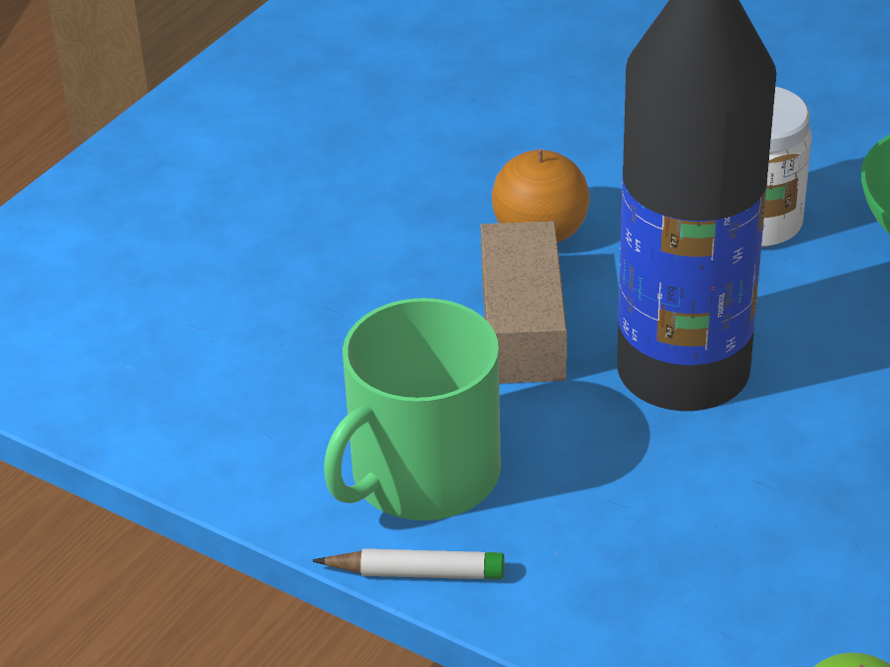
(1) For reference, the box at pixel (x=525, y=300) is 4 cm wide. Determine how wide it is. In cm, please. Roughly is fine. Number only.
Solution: 4
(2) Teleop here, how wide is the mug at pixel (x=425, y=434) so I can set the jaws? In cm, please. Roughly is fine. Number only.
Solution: 7
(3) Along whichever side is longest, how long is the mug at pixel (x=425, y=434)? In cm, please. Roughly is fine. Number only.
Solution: 11
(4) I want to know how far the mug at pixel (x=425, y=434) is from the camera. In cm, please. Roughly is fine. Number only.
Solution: 97
